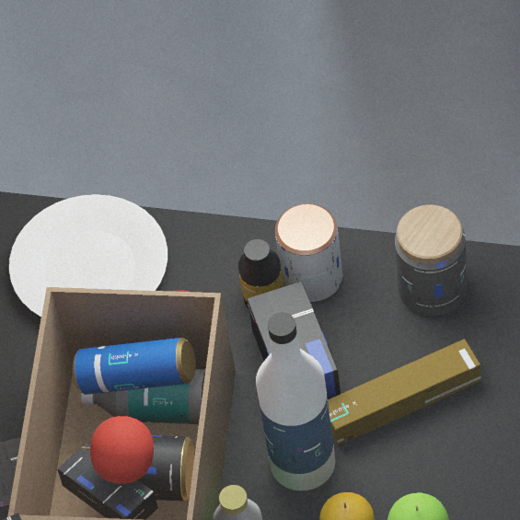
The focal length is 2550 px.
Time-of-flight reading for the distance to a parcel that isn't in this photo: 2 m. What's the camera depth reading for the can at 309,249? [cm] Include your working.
Actual size ~ 12.3 cm
Edge pixels: (303, 204), (315, 301)
Size in the image = sqrt((315 - 303)**2 + (301 - 204)**2) = 98 px
Distance from the camera = focal length * actual size / size in the image = 2550 * 12.3 / 98 = 320.1 cm
